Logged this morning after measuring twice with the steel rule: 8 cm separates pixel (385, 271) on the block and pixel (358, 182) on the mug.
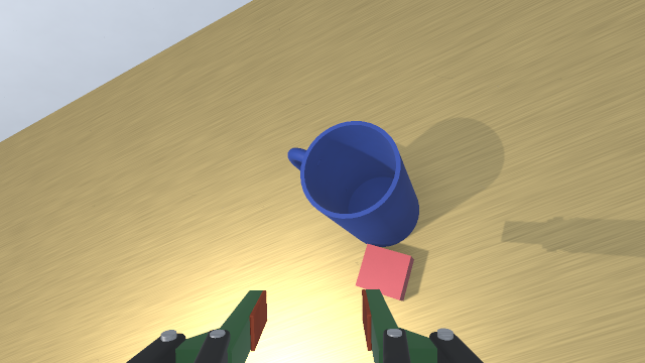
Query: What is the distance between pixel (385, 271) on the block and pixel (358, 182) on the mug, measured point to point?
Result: 8 cm
